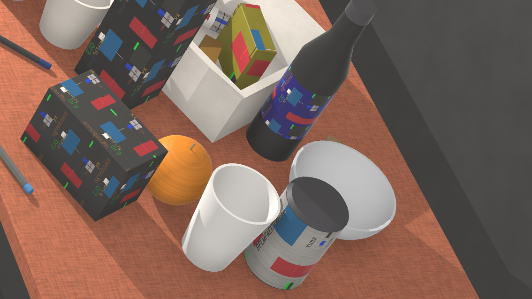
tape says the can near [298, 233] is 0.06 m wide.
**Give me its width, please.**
0.06 m.

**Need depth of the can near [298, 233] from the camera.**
1.84 m.

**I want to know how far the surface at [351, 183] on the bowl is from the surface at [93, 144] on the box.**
0.34 m.

